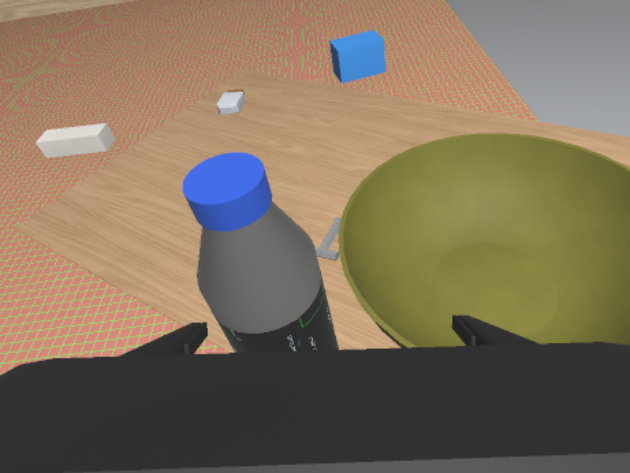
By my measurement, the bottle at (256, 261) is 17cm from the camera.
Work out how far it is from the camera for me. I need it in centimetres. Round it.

17cm

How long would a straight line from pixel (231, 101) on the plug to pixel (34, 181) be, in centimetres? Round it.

24cm

